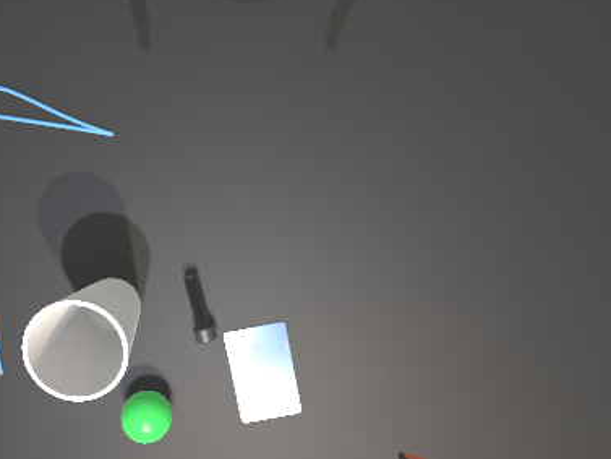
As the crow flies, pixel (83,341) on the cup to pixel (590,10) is 46.6 centimeters.
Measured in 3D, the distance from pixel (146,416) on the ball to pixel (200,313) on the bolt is 9.3 centimeters.
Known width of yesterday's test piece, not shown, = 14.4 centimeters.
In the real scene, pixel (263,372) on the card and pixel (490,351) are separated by 19.7 centimeters, point to point.
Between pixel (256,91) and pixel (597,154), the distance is 27.8 centimeters.
